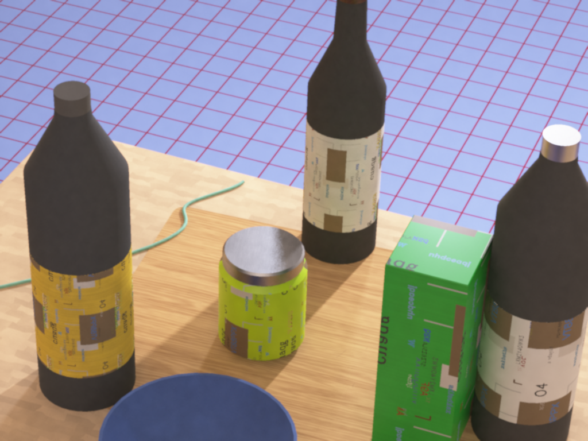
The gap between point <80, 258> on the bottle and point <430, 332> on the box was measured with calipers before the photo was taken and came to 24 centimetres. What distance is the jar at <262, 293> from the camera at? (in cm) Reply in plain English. The distance between the lens and the jar at <262, 293> is 125 centimetres.
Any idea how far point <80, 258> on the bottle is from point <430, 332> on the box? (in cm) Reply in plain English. Between point <80, 258> on the bottle and point <430, 332> on the box, the distance is 24 centimetres.
